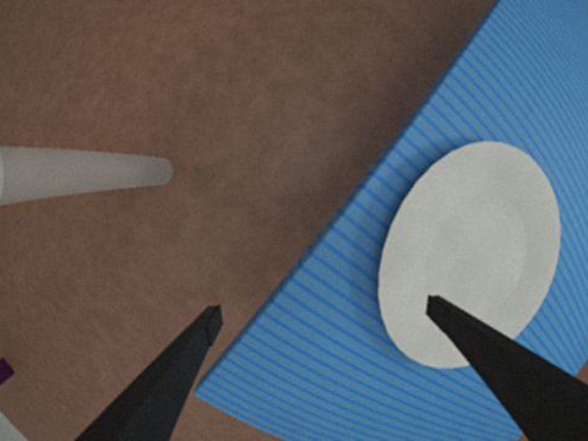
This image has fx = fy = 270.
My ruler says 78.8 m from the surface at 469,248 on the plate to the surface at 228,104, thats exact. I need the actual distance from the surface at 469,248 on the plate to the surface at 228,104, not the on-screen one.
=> It looks closer to 78.8 centimeters, so I'd double-check that 78.8 m.
